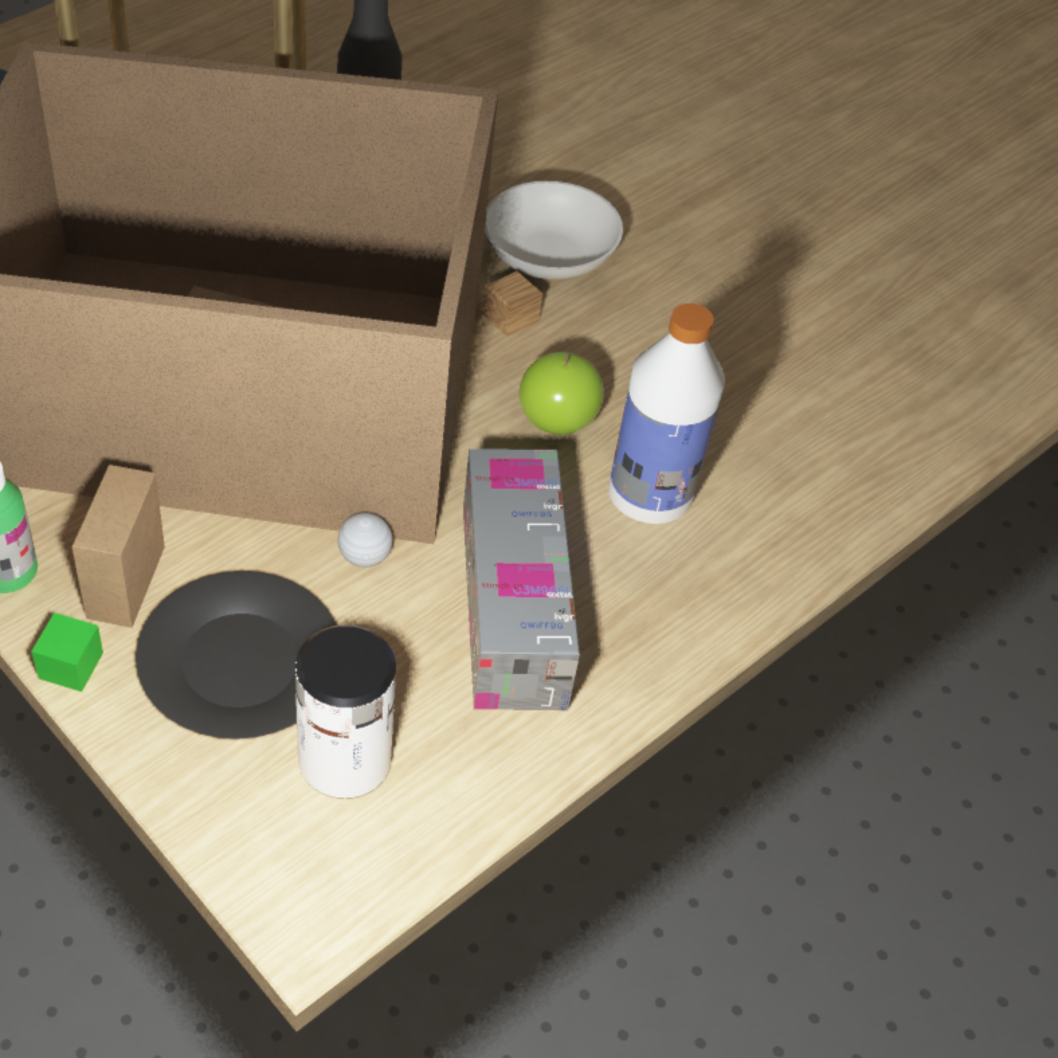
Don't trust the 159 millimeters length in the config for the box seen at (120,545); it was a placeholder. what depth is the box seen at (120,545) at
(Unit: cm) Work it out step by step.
Actual size ≈ 12.0 cm
Opposite edges: (89, 618), (148, 472)
Size in pixels = sqrt((148 - 89)^2 + (618 - 472)^2) = 157 px
Focal length ≈ 1550 px
Depth = focal length * actual size / size in pixels = 1550 * 12.0 / 157 = 118.5 cm
